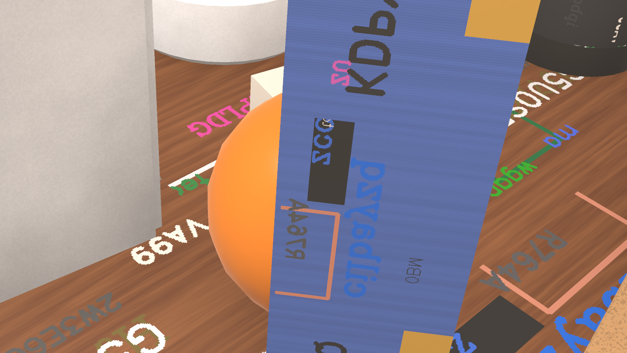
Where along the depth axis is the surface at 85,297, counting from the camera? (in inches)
11.3in.

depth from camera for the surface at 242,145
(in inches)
10.1in.

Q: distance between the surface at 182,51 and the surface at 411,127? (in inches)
9.8in.

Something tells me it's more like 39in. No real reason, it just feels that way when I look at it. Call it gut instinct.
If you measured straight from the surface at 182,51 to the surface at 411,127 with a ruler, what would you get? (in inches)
9.8in.

